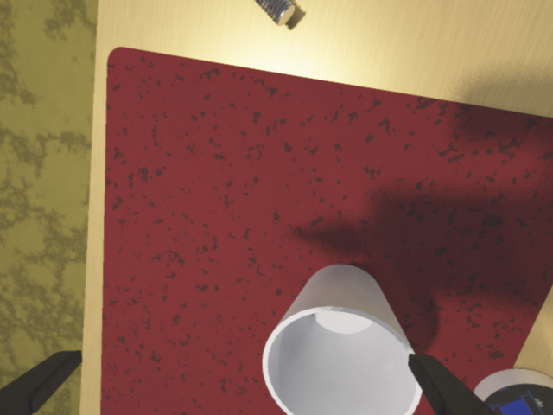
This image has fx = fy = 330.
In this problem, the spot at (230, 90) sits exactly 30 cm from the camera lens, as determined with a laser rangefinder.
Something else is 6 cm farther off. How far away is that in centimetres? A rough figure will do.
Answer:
36
